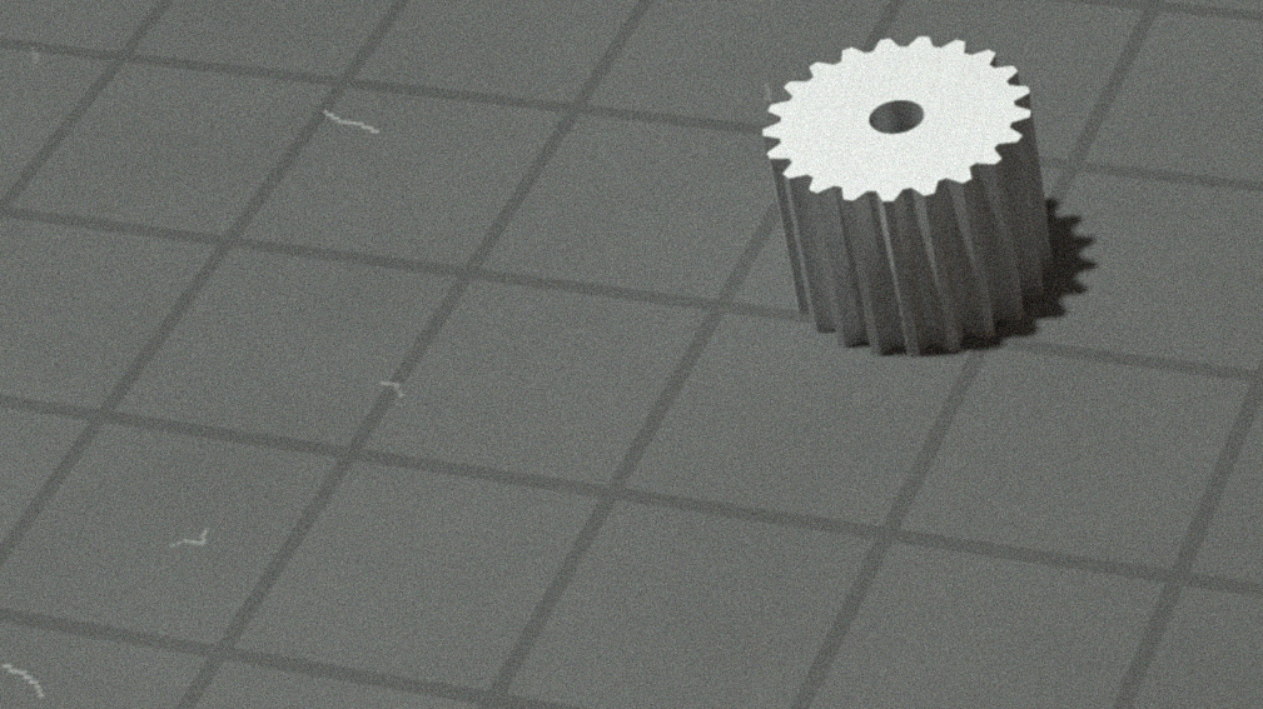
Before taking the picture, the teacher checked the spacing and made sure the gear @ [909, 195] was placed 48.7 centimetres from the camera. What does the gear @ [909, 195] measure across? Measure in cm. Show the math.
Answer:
Depth ≈ 48.7 cm (given)
Endpoints: (778, 217), (1040, 176)
Size in the image = √((1040 - 778)² + (217 - 176)²) = 265 px
Focal length ≈ 4140 px
Real size = depth × size in the image / focal length = 48.7 × 265 / 4140 = 3.1 cm
